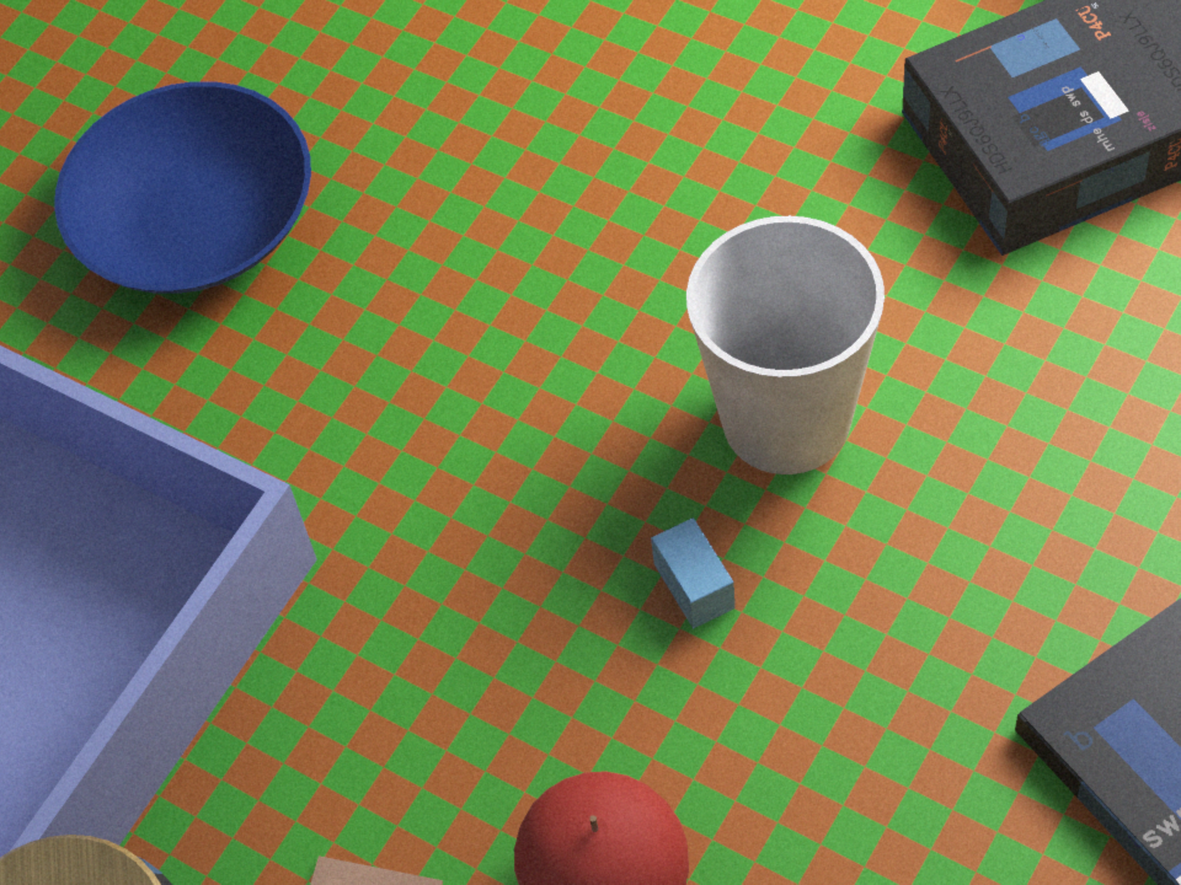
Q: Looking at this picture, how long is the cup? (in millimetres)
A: Estimated 109 mm.
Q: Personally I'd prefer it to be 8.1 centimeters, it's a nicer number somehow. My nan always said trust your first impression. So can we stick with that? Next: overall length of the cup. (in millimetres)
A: Somewhere around 109 mm.
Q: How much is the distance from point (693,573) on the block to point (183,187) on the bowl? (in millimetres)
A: roughly 333 mm
